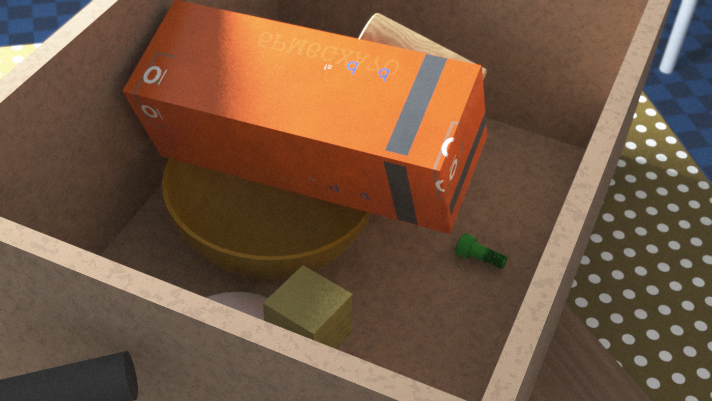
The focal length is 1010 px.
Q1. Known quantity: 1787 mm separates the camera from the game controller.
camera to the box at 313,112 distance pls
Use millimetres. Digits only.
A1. 568

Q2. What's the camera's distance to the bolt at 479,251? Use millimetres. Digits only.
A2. 669

